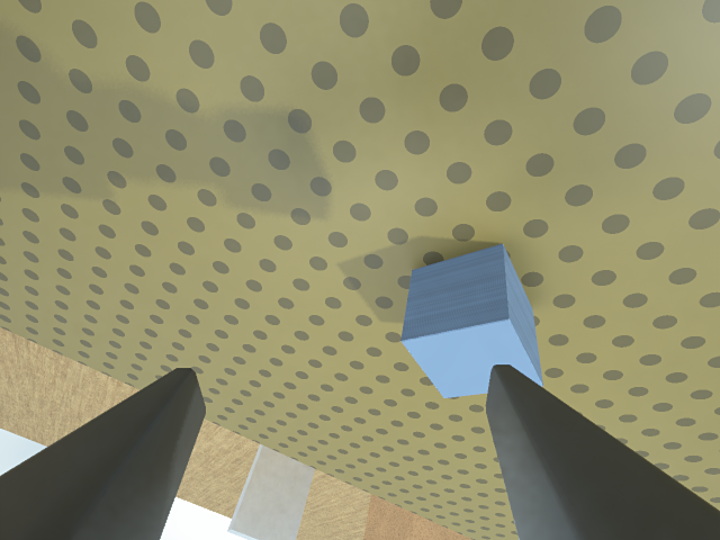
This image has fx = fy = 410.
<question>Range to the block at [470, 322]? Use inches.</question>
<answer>6.2 inches</answer>
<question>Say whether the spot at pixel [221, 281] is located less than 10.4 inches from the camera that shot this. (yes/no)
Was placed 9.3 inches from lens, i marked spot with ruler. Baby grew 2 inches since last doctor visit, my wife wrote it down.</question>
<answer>yes</answer>
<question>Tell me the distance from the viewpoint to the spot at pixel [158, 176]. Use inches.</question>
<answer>7.6 inches</answer>
